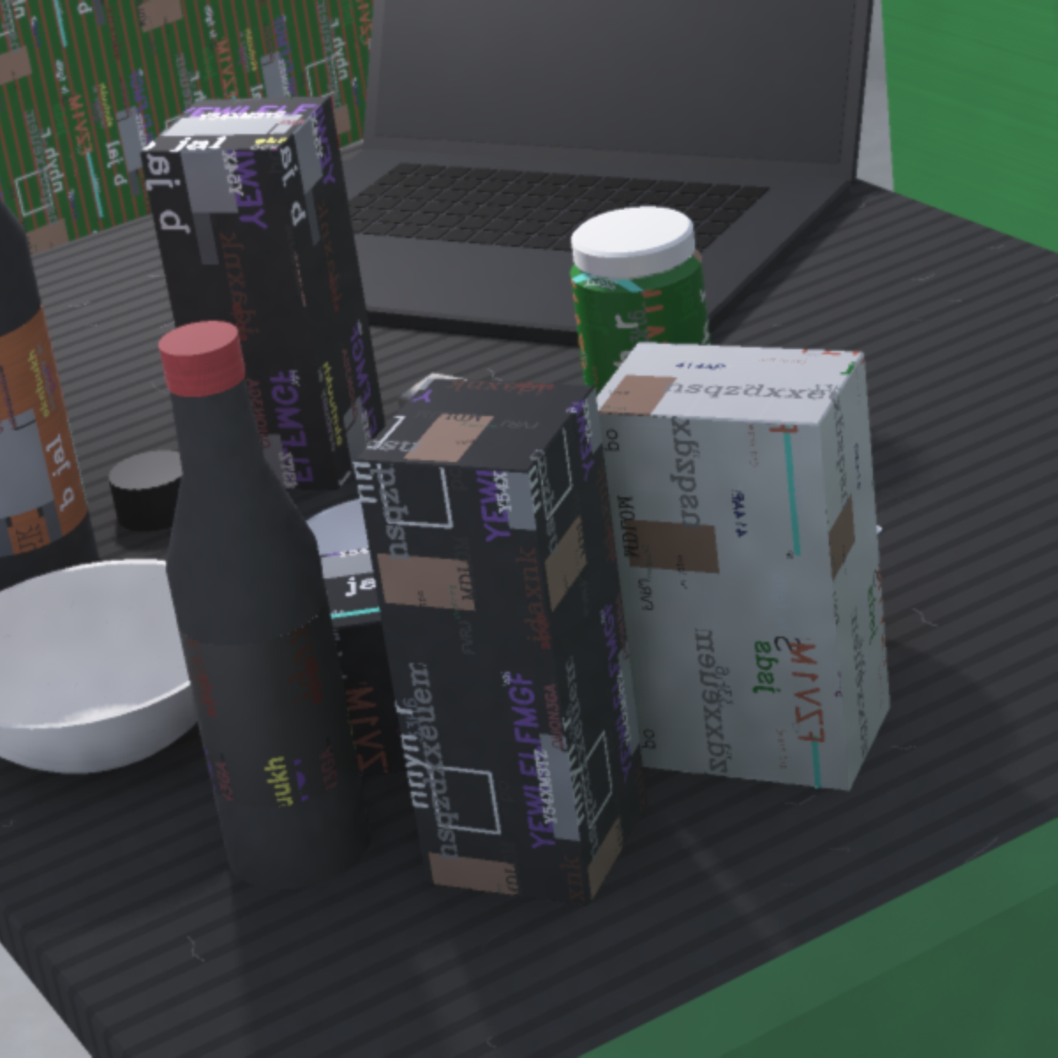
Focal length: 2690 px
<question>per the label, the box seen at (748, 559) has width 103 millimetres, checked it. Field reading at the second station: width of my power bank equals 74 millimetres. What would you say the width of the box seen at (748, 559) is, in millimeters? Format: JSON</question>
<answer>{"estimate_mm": 103}</answer>
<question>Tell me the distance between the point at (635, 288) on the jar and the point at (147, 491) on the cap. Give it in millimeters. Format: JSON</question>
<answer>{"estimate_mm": 263}</answer>
